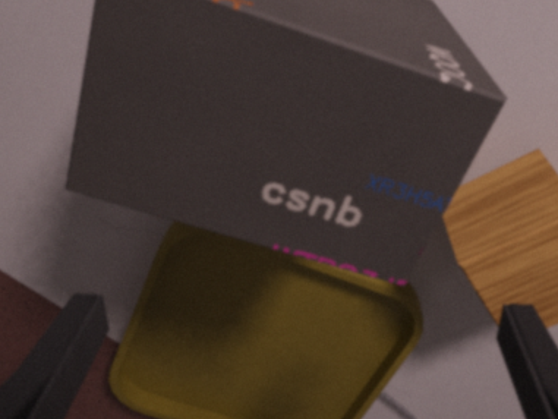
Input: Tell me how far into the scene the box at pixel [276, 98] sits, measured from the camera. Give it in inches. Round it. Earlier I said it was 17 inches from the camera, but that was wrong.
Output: About 4 inches.
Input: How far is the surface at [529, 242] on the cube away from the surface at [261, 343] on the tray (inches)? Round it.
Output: About 6 inches.
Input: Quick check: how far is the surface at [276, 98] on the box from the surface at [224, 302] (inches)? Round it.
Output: About 7 inches.
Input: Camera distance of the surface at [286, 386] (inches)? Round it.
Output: About 12 inches.
